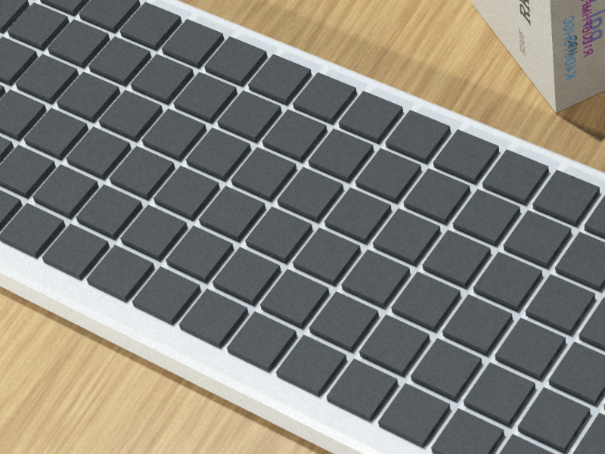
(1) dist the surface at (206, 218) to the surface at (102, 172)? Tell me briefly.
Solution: 1.7 inches
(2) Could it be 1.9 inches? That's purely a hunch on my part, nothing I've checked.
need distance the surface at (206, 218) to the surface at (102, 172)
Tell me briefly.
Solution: Looks like 1.7 inches.
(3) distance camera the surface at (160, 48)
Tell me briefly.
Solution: 28.7 inches from the camera.
